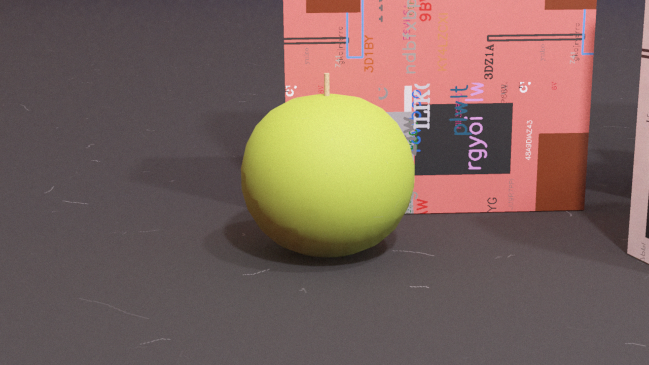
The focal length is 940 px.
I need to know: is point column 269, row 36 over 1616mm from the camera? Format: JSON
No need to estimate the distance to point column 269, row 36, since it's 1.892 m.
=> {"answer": true}
